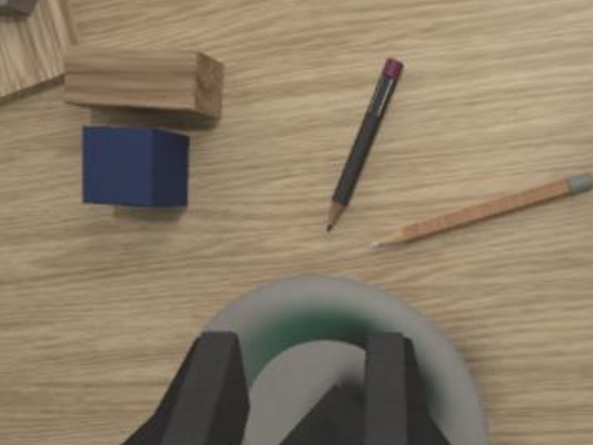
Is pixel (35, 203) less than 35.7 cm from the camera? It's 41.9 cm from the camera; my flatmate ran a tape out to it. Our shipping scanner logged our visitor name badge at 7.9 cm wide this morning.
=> no
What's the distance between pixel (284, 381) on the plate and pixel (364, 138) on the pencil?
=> 14.9 cm
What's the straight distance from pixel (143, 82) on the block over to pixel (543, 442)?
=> 29.5 cm
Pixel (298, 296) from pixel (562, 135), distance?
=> 16.8 cm
